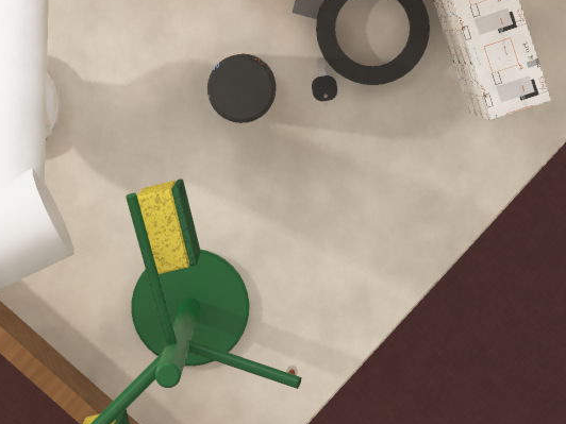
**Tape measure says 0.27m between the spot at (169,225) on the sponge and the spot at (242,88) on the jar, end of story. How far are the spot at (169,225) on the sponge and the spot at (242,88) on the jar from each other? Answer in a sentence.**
The distance from the spot at (169,225) on the sponge to the spot at (242,88) on the jar is 0.27m.

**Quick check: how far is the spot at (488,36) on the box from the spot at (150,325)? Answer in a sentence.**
The straight-line distance between the spot at (488,36) on the box and the spot at (150,325) is 0.52m.

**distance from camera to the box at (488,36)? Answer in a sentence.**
Along the camera's viewing axis, the box at (488,36) is 2.13m out.

